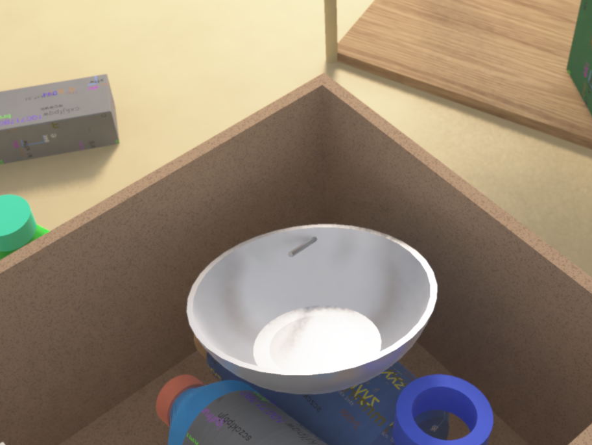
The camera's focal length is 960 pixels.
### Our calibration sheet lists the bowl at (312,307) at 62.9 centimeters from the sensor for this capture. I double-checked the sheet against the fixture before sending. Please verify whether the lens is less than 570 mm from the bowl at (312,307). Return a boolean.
false

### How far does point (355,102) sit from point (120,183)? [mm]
roughly 314 mm

